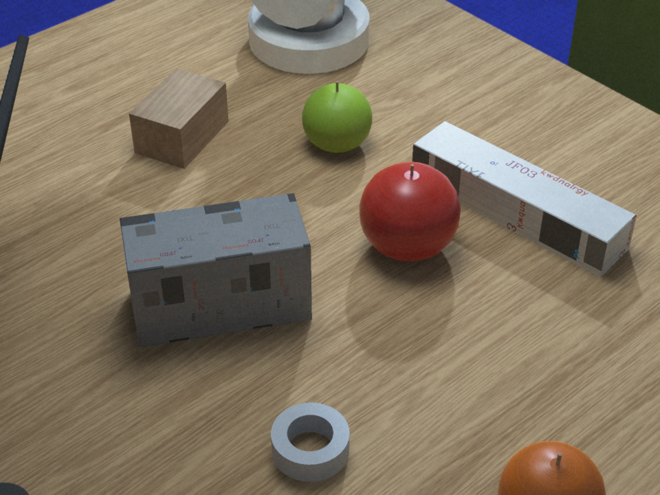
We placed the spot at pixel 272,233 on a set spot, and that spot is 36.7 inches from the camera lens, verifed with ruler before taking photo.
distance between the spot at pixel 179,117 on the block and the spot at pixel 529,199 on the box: 13.1 inches
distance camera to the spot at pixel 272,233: 36.7 inches
